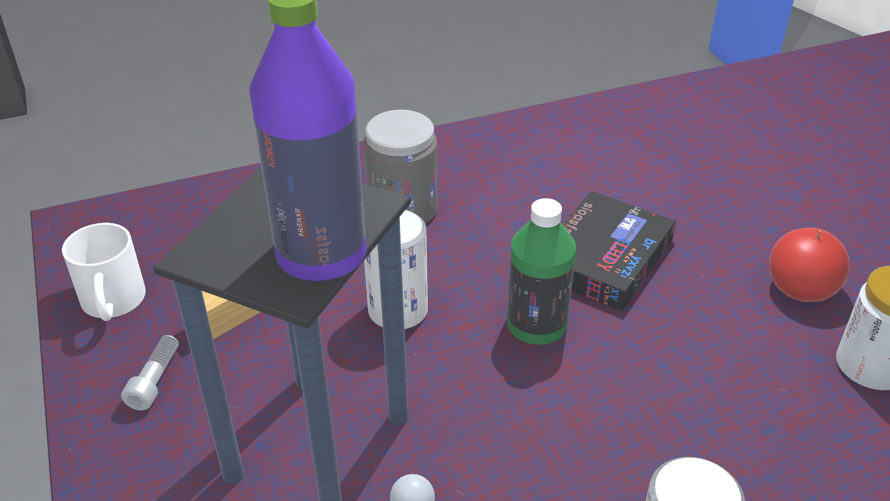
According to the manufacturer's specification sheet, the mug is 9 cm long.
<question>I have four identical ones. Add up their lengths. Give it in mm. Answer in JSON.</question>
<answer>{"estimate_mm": 360}</answer>
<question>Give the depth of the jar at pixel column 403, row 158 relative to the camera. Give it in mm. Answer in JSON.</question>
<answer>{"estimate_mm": 936}</answer>
